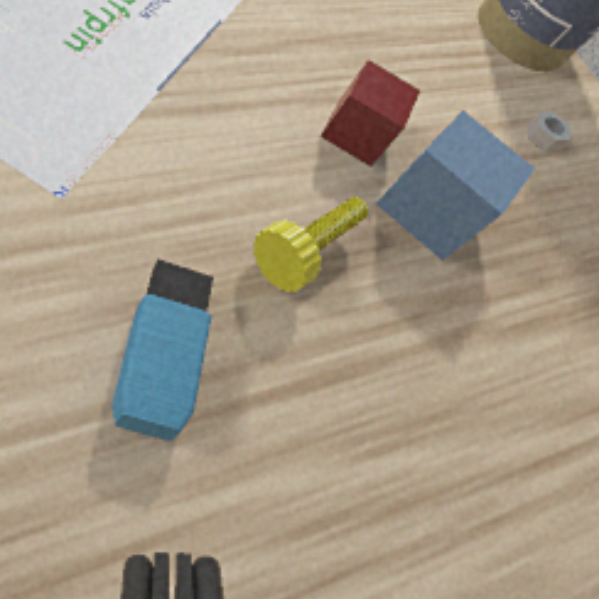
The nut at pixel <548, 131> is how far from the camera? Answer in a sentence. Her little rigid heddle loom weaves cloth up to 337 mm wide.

The camera is separated from the nut at pixel <548, 131> by 333 mm.

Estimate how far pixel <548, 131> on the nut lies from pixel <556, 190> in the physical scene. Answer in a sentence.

In the real scene, pixel <548, 131> on the nut and pixel <556, 190> are separated by 28 mm, point to point.

